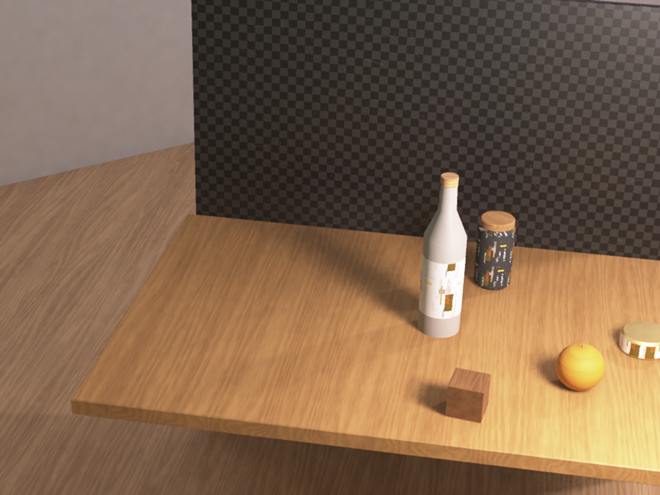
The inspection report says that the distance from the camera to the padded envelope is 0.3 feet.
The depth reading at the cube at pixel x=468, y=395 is 6.6 feet.
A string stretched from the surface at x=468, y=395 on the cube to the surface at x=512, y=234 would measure 1.5 feet.
